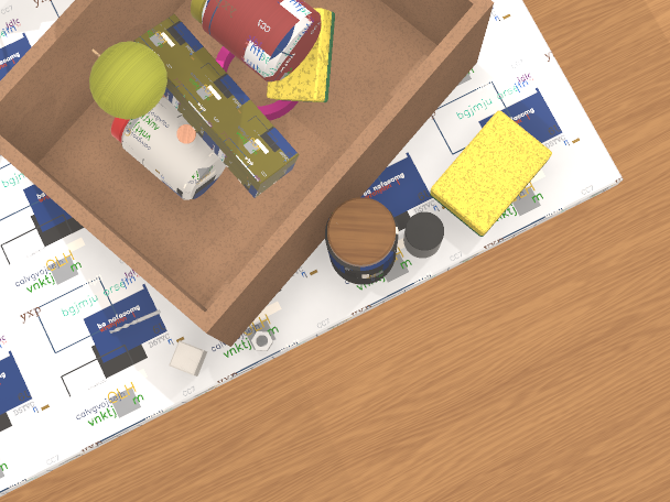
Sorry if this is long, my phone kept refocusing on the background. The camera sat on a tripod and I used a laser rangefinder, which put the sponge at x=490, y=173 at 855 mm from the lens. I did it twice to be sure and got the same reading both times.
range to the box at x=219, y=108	801 mm
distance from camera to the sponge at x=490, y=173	855 mm
